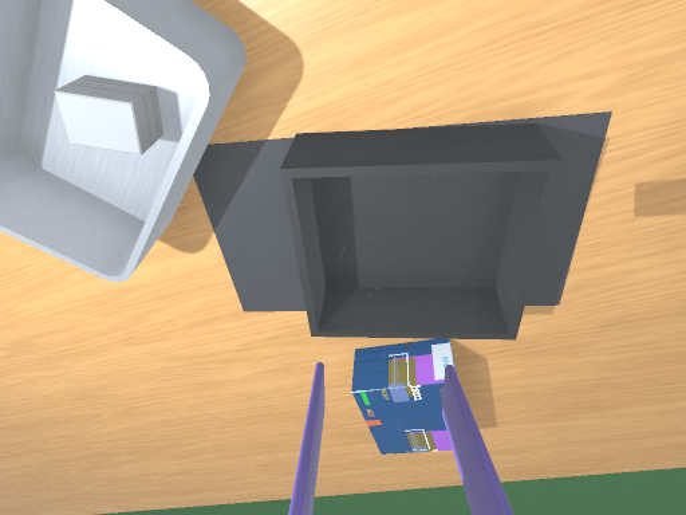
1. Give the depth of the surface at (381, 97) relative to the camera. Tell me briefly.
Somewhere near 34.2cm.
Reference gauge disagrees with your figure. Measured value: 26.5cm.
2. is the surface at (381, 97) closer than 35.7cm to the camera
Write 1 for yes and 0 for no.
1
